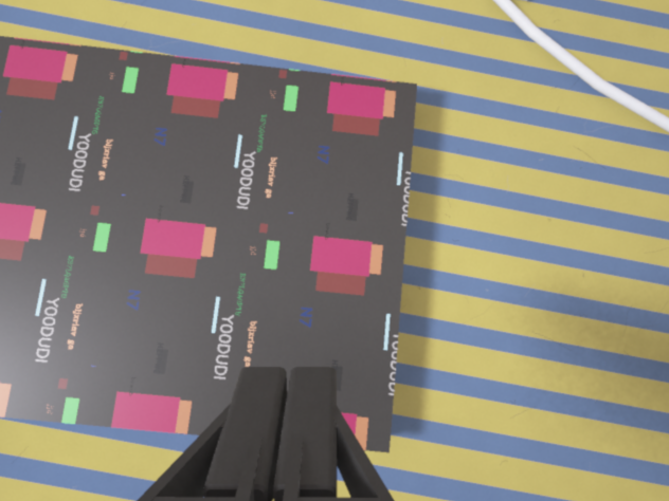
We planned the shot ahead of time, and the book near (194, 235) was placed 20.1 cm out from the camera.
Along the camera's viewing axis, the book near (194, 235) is 20.1 cm out.
